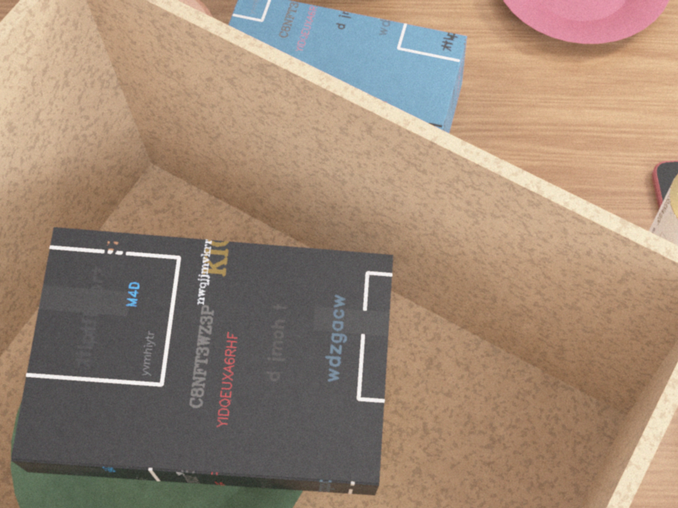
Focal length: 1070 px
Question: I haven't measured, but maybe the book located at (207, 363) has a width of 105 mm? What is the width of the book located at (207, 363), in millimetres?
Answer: 130 mm

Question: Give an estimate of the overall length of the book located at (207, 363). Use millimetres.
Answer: 184 mm

